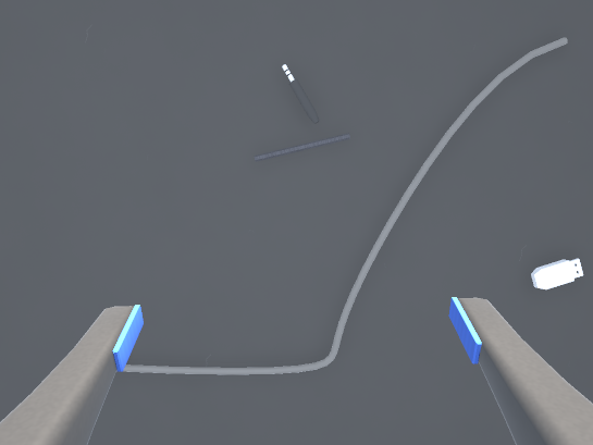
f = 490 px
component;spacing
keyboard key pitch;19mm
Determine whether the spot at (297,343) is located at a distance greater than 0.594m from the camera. No.
